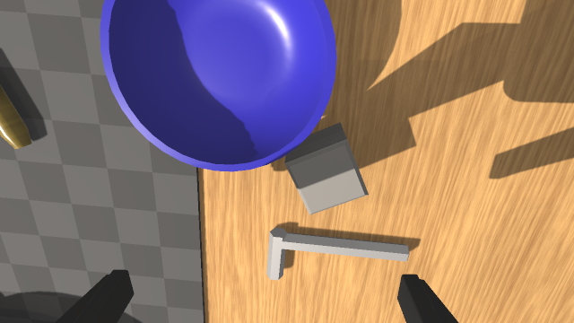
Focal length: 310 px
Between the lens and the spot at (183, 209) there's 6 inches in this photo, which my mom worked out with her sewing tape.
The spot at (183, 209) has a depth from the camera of 6 inches.
